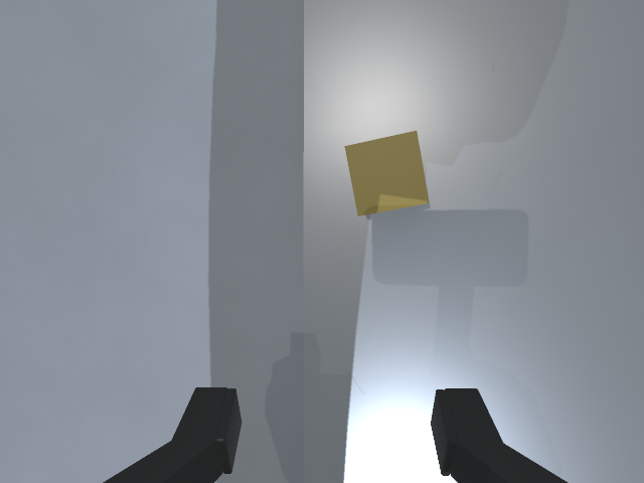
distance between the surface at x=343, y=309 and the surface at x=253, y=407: 7.5 cm
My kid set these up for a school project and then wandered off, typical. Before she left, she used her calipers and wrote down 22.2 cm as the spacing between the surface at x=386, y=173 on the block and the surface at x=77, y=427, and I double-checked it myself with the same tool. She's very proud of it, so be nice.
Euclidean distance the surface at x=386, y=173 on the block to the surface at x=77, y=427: 22.2 cm
